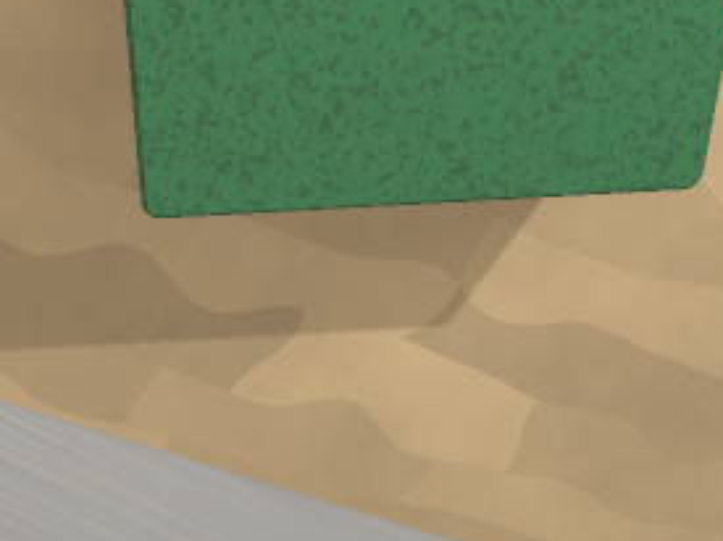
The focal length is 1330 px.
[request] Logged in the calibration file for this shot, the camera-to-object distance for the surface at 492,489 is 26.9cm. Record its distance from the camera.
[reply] 26.9cm
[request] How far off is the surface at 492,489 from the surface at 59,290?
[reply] 9.7cm
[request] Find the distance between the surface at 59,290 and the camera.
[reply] 23.2cm
